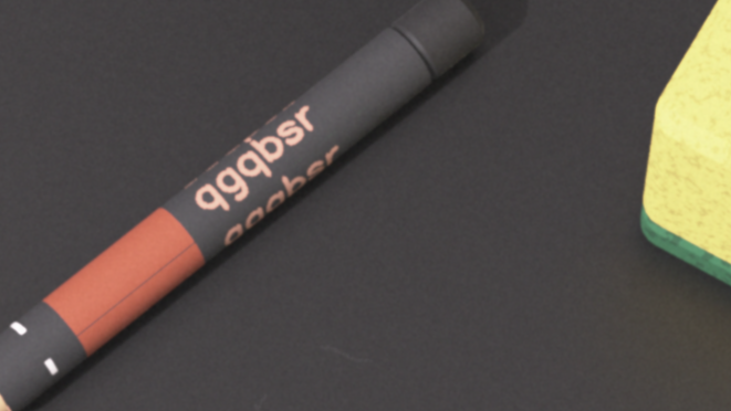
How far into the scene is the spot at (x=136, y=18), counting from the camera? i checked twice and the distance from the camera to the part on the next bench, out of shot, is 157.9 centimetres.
Maybe 56.6 centimetres.
